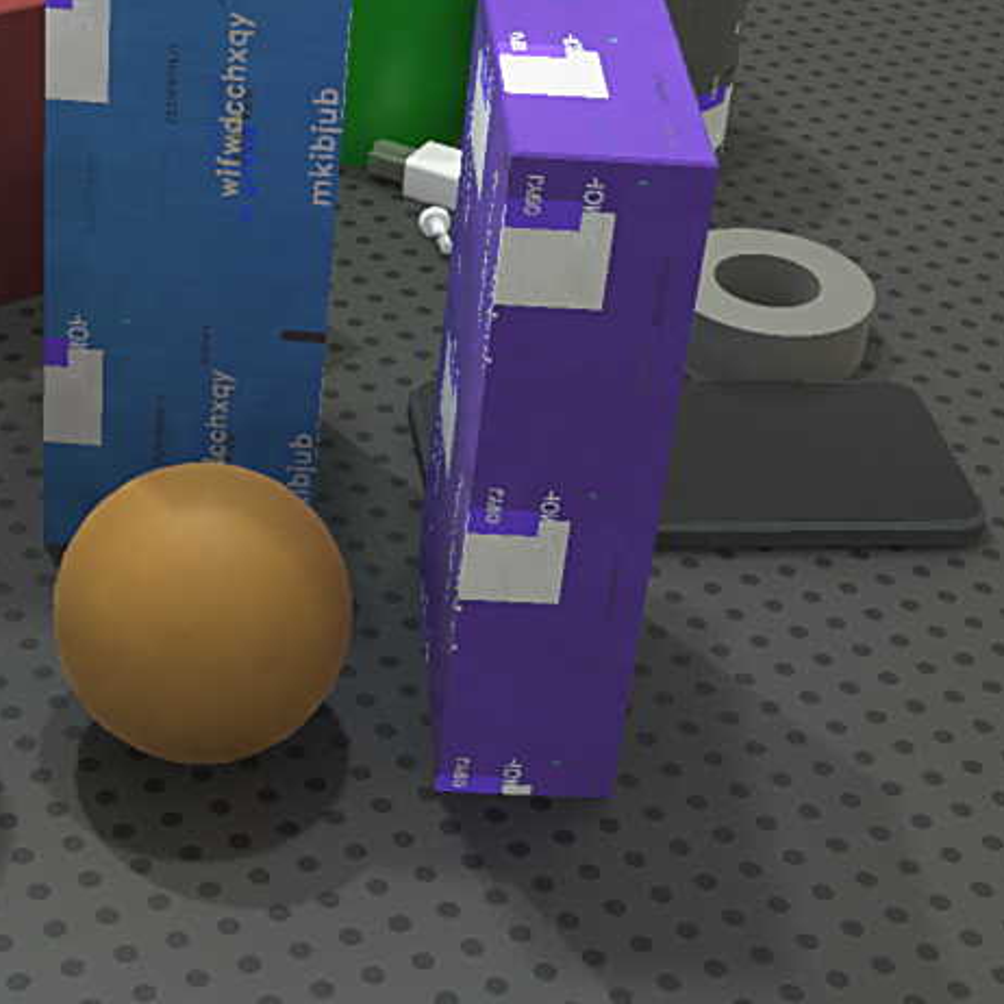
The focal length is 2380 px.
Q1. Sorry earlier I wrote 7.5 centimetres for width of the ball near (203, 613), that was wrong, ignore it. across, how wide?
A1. about 6.5 centimetres

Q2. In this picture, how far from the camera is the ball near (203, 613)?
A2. about 49.7 centimetres

